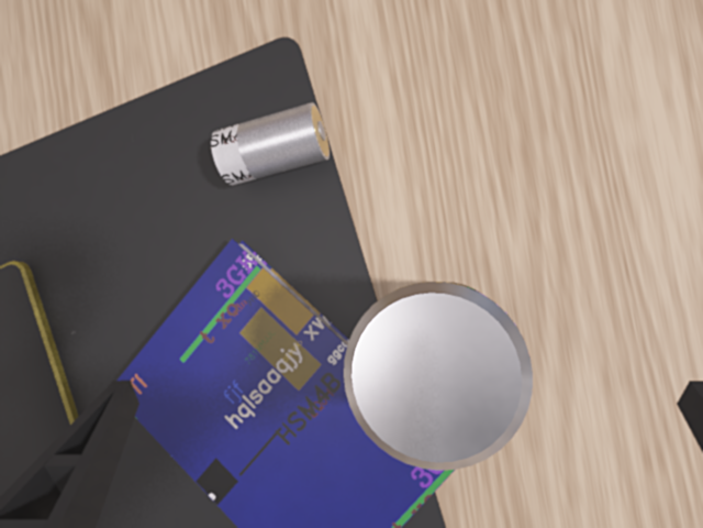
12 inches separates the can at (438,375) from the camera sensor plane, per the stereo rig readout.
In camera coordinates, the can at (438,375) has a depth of 12 inches.
